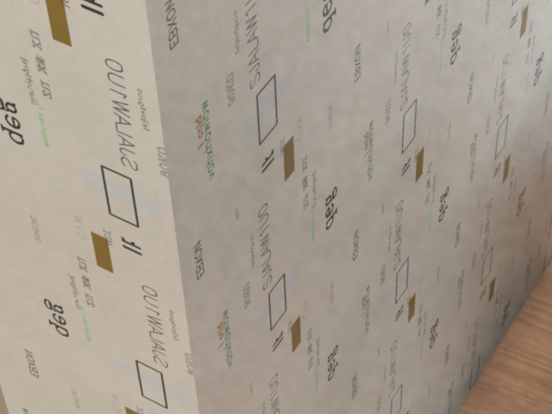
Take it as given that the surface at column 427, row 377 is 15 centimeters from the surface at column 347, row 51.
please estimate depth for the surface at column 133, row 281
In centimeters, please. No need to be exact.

24 centimeters

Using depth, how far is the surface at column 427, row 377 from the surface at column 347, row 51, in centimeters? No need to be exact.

15 centimeters

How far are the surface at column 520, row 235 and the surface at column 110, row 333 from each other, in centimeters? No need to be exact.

18 centimeters

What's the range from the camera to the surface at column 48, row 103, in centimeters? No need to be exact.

22 centimeters

